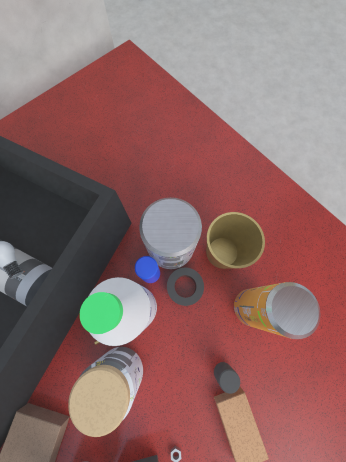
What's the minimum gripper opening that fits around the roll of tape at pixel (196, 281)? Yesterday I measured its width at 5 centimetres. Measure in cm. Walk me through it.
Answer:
Real size ~ 5.0 cm (from the question)
Answer: 5.0 cm
